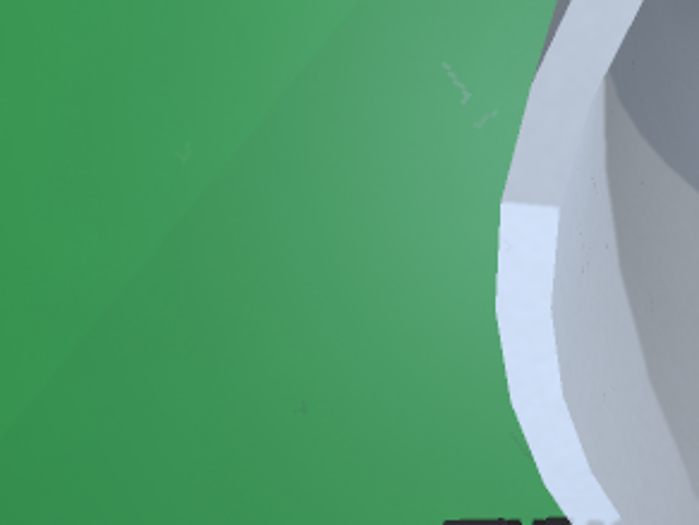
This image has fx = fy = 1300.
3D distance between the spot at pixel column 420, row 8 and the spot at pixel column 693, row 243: 7.5 centimeters
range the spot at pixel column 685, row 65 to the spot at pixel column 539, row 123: 6.6 centimeters
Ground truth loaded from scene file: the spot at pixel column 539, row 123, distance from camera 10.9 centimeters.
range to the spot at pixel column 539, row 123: 10.9 centimeters
